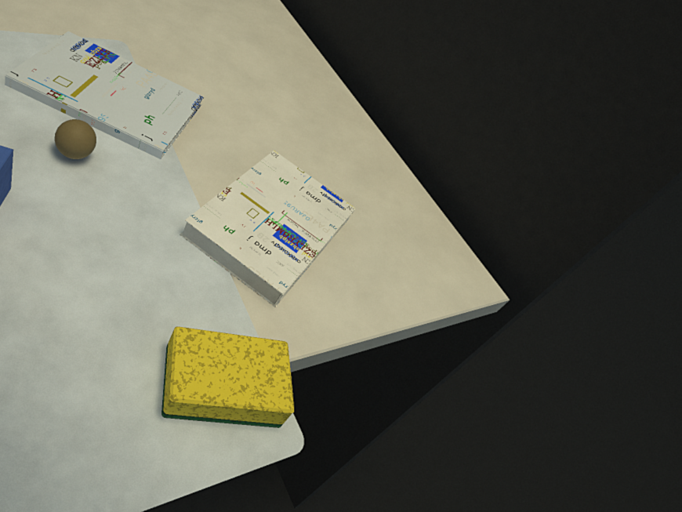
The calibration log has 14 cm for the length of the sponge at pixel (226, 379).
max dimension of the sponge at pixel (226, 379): 14 cm.
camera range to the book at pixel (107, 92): 90.8 cm.
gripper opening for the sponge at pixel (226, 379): 9.6 cm.
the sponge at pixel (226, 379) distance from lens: 61.4 cm.
